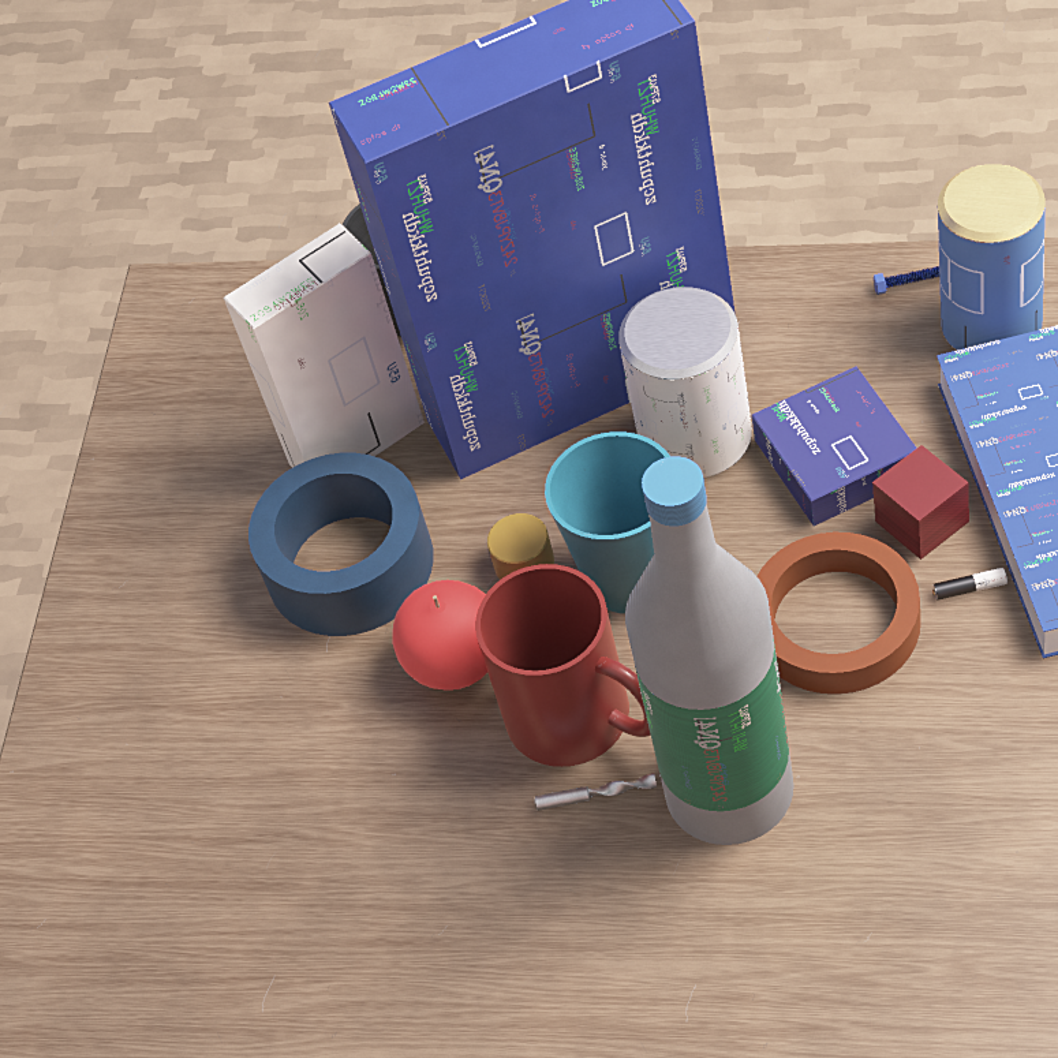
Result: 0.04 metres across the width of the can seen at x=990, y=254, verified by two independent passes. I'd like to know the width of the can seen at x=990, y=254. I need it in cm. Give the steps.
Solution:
Physical size ~ 4.0 cm (from the question)
No estimate is needed, so the answer is 4.0 cm.
